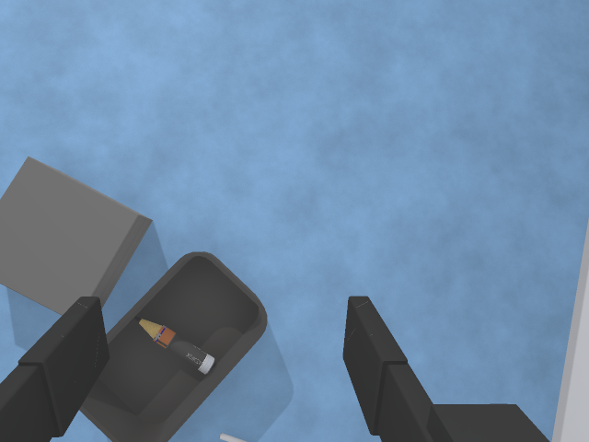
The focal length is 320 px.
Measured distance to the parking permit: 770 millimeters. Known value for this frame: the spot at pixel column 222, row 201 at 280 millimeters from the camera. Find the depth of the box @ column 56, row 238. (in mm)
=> The camera is 211 millimeters from the box @ column 56, row 238.
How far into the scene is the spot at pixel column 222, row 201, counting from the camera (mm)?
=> The camera is 280 millimeters from the spot at pixel column 222, row 201.
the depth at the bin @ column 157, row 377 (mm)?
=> The depth is 254 millimeters.
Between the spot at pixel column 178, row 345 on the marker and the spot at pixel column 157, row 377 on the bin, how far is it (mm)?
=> 36 millimeters
